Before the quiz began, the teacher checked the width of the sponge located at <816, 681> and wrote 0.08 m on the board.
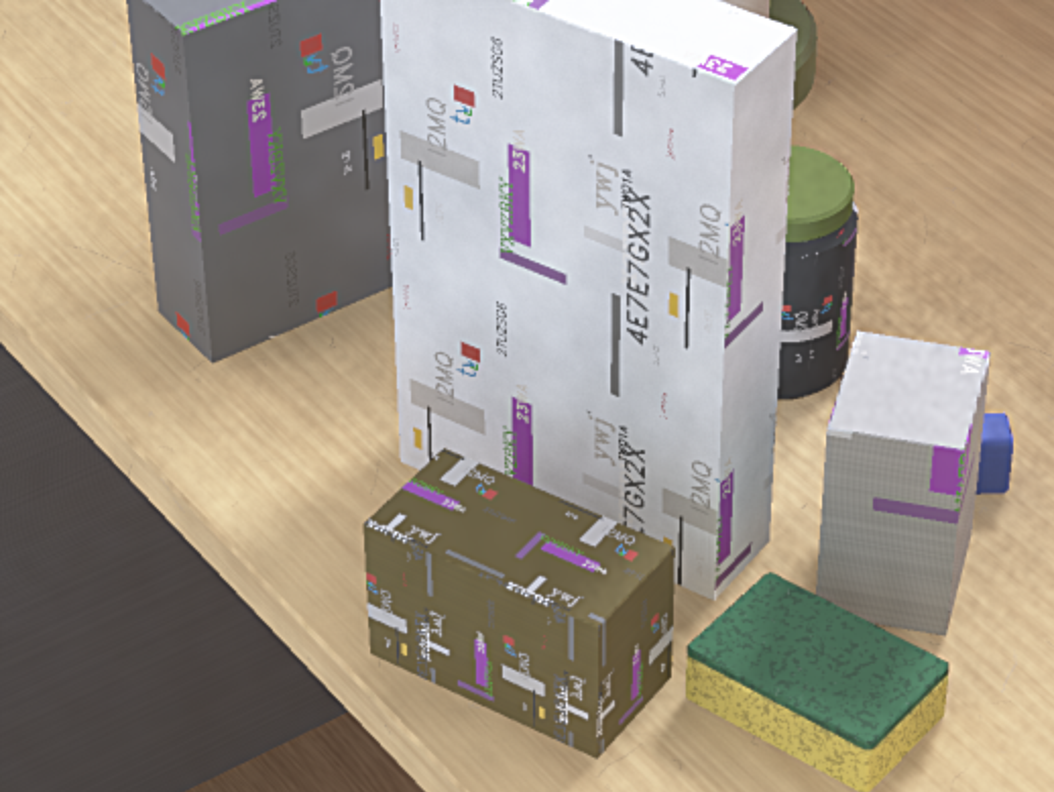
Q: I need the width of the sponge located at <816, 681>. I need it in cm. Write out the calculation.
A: Actual span = 8.0 cm (given)
Answer: 8.0 cm
